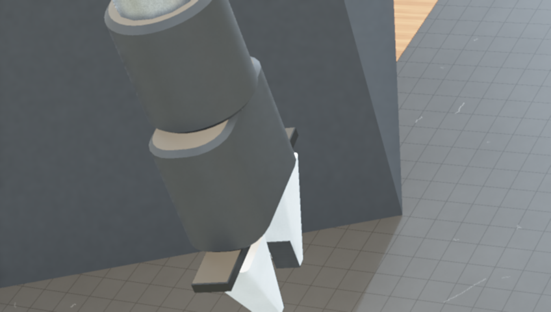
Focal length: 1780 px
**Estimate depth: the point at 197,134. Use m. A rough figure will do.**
0.8m

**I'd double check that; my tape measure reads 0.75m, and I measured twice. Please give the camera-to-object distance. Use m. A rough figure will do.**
0.75m

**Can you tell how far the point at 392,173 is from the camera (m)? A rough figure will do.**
1.06m

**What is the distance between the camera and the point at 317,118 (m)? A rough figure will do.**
1.04m

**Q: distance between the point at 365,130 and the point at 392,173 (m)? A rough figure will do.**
0.04m

